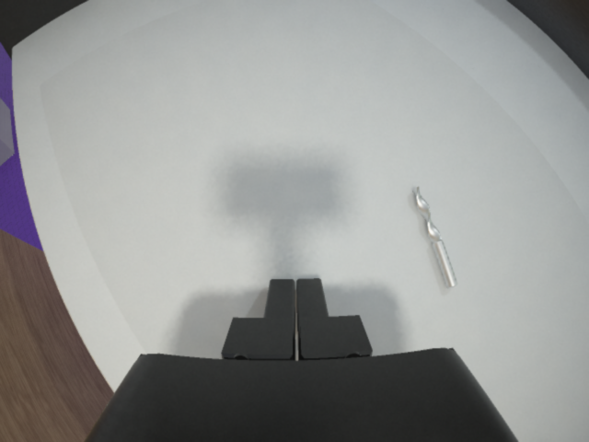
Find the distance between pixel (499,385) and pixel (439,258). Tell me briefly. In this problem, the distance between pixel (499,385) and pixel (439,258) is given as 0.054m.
It comes to 0.054m.
